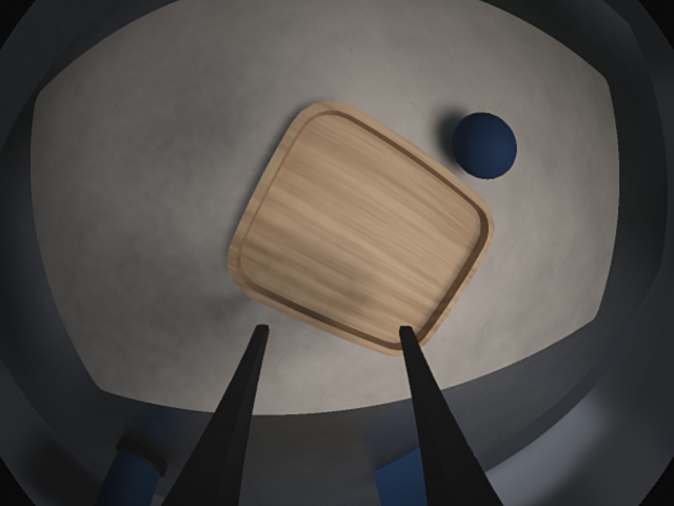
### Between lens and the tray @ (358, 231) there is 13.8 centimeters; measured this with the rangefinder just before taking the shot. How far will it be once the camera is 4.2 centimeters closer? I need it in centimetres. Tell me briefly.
It works out to 9.6 centimeters.

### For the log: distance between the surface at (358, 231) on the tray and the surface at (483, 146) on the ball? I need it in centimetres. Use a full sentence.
In the real scene, the surface at (358, 231) on the tray and the surface at (483, 146) on the ball are separated by 8.4 centimeters, point to point.

